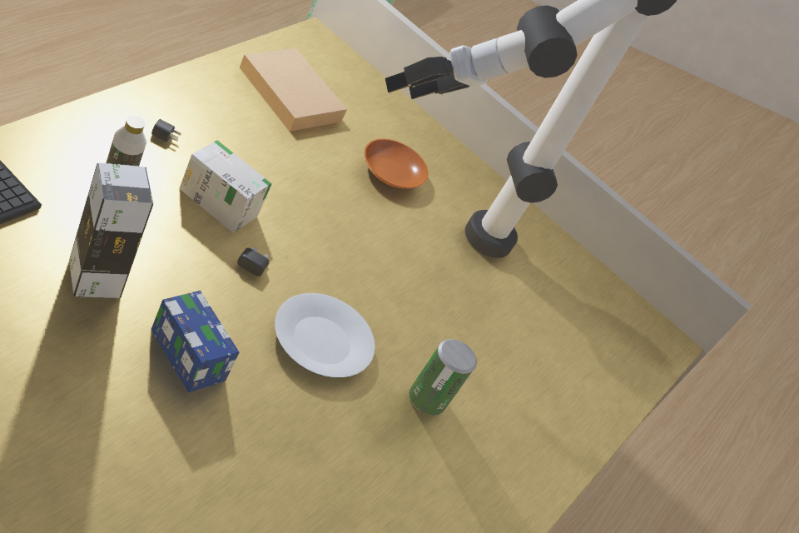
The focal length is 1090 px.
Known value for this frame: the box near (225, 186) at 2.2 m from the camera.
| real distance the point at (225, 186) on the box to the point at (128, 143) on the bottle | 0.2 m. |
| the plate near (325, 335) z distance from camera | 2.2 m. |
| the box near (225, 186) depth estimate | 2.2 m. |
